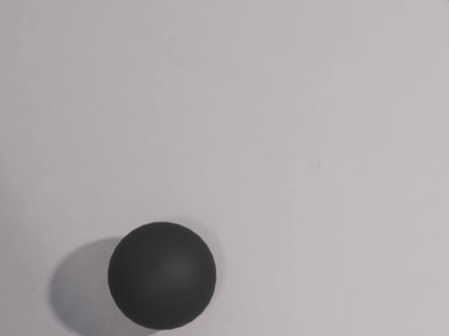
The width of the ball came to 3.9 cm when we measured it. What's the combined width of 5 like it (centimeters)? 19.5 cm
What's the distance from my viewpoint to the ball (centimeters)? roughly 31.6 cm
